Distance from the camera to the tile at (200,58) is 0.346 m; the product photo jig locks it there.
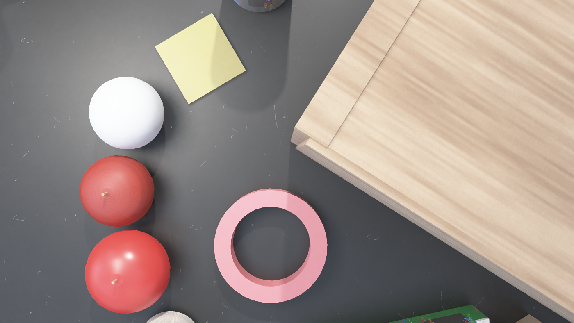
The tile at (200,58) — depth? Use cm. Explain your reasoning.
Depth = 34.6 cm, as given
There's nothing to calculate: the depth is 34.6 cm.
